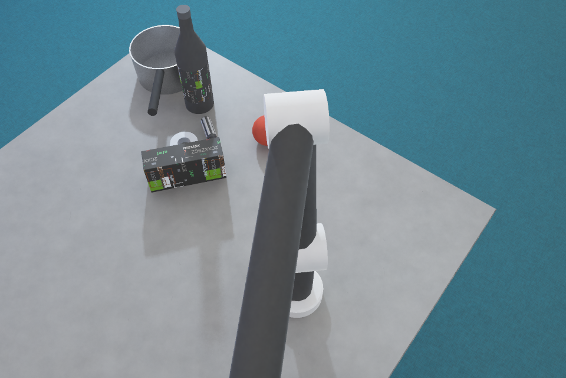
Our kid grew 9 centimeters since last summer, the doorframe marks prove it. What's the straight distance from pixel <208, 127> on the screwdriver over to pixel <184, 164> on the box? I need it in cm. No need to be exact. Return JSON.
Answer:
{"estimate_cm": 17}
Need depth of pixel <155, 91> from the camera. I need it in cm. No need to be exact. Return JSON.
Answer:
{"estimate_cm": 132}
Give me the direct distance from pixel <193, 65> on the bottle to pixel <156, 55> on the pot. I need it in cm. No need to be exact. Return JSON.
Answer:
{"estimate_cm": 31}
